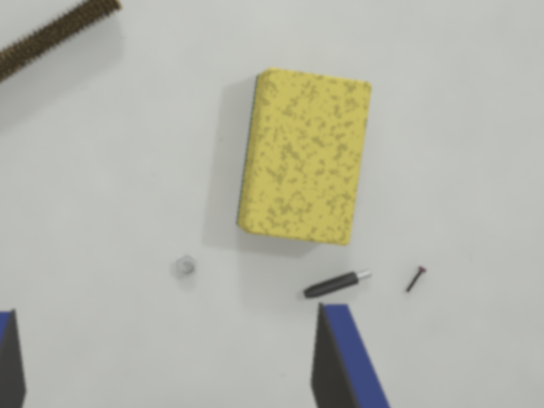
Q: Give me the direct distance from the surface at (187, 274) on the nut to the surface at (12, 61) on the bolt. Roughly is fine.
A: approximately 0.18 m
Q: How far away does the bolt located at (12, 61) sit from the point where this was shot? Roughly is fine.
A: approximately 0.39 m
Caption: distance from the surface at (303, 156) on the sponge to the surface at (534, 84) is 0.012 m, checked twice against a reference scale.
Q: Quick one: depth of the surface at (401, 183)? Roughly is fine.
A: approximately 0.47 m
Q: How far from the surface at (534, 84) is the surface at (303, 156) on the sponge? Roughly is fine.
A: Roughly 0.18 m. The 0.012 m figure must have the wrong number or unit.
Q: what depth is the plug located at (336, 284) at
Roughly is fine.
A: approximately 0.46 m
